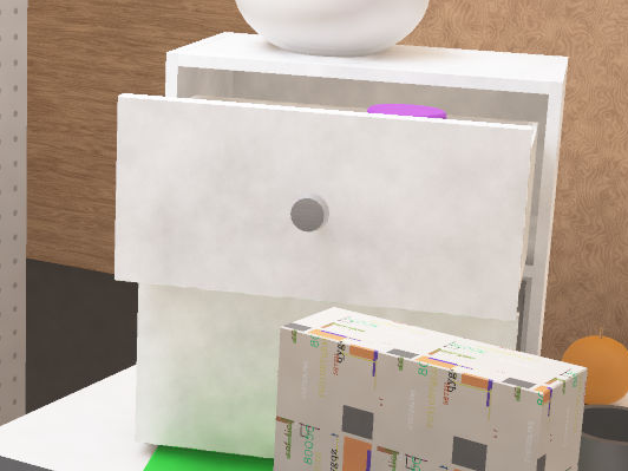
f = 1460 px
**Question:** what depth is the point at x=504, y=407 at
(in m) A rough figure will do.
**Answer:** approx. 0.79 meters

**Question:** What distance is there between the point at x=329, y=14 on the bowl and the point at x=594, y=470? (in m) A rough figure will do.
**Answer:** approx. 0.42 meters

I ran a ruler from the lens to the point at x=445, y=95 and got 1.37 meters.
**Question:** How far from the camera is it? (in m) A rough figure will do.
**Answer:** 1.37 meters

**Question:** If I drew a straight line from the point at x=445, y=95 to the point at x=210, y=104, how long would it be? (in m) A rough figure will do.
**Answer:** approx. 0.39 meters

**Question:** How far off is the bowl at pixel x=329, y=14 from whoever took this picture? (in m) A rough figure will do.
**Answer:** approx. 1.19 meters

